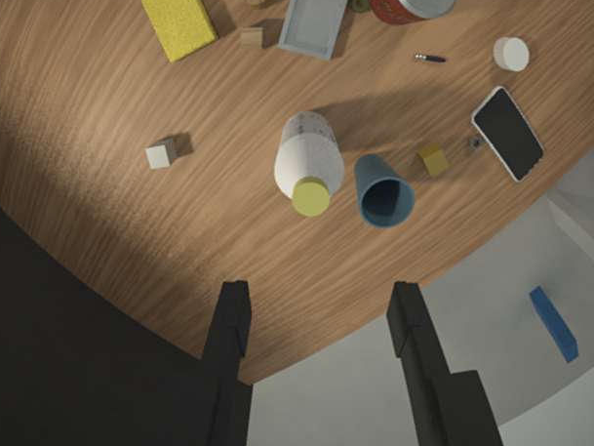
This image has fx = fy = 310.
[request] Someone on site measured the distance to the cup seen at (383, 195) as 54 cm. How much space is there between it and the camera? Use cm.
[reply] 54 cm
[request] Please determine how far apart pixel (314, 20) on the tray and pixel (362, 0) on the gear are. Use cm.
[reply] 8.6 cm
